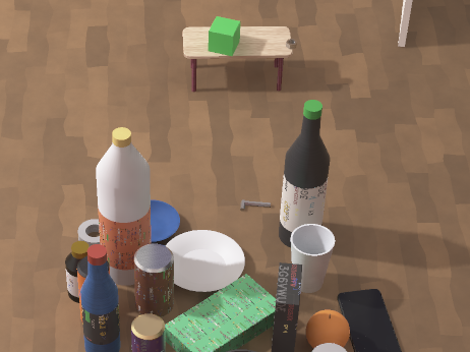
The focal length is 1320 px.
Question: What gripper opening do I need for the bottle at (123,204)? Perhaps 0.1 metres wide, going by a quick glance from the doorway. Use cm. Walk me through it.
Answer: Depth: about 217.4 cm
Endpoints: (98, 207), (149, 205)
Apparent size = sqrt((149 - 98)^2 + (207 - 205)^2) = 51 px
Real size = depth * apparent size / focal length = 217.4 * 51 / 1320 = 8.4 cm
